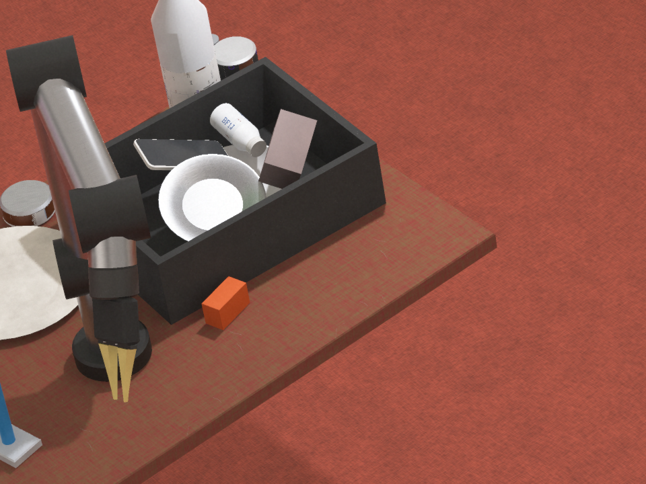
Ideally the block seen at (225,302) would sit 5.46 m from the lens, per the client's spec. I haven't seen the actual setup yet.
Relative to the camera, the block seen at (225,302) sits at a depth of 4.92 m.
